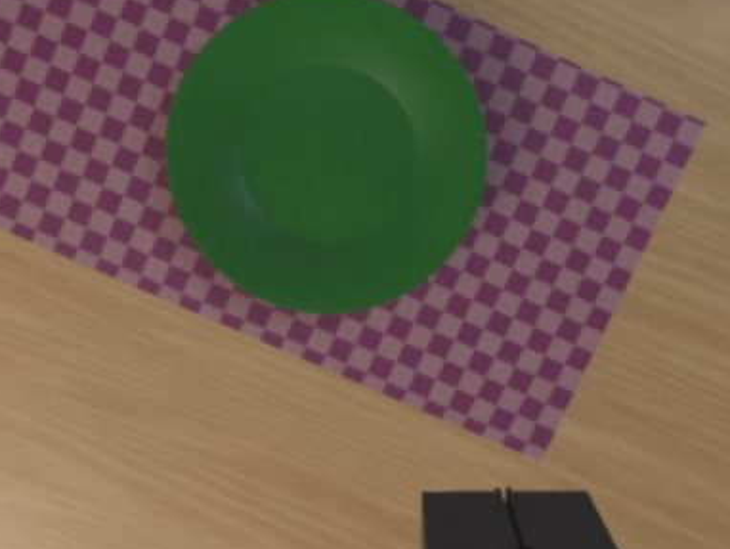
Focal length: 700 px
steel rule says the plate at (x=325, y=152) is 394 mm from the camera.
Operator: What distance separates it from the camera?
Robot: 394 mm
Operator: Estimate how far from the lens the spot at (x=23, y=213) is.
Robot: 414 mm
